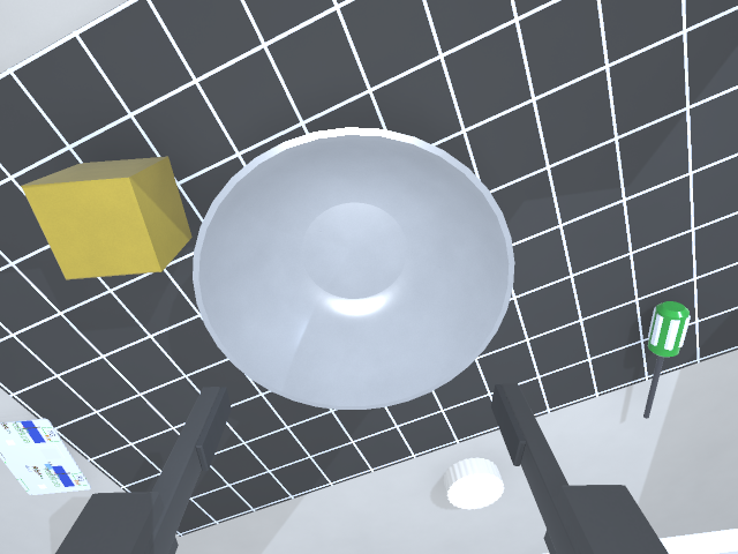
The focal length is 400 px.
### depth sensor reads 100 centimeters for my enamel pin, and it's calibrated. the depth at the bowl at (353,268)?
About 25.8 centimeters.

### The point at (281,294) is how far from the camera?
About 25.5 centimeters.

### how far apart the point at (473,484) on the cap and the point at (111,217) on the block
About 34.2 centimeters.

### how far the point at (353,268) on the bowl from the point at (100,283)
About 16.3 centimeters.

